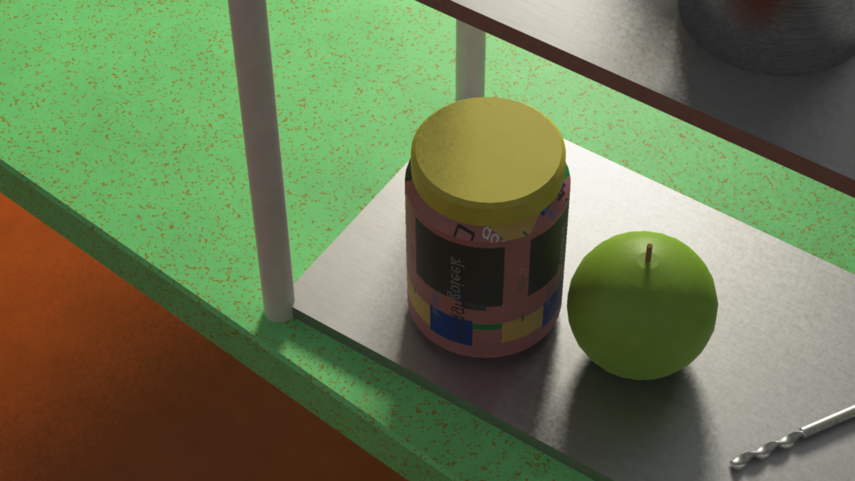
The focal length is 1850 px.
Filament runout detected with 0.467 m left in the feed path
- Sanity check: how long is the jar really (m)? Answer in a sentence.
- The true length of the jar, not its pixel size, is 0.122 m.
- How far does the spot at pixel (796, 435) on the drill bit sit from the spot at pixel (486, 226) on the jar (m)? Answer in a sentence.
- A string stretched from the spot at pixel (486, 226) on the jar to the spot at pixel (796, 435) on the drill bit would measure 0.173 m.
